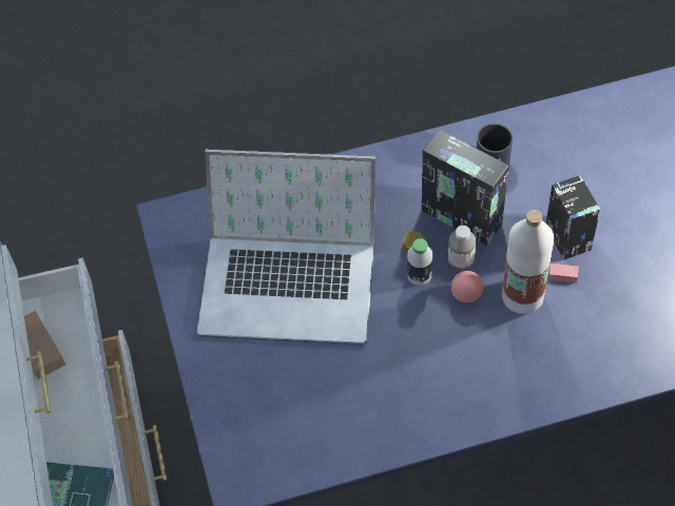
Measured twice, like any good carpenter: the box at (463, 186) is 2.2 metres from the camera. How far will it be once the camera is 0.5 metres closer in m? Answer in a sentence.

That would be 1.7 metres.

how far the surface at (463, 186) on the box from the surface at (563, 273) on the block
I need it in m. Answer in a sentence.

It comes to 0.22 metres.

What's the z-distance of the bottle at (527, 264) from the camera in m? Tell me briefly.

2.1 metres from the camera.

